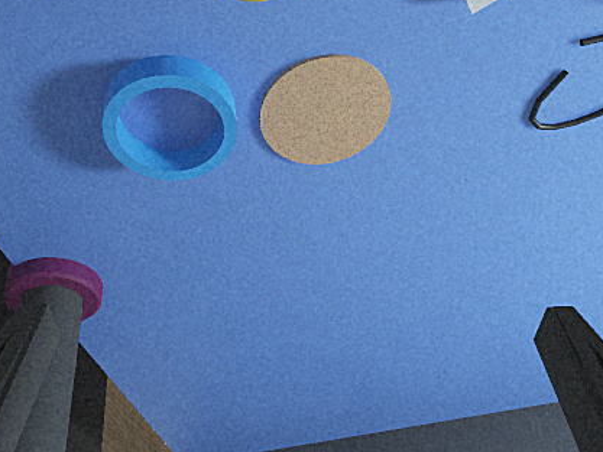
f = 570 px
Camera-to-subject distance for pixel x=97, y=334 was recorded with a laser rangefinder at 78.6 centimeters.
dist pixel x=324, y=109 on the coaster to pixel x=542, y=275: 47.4 centimeters
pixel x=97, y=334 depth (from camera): 78.6 centimeters
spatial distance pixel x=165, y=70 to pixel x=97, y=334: 46.3 centimeters
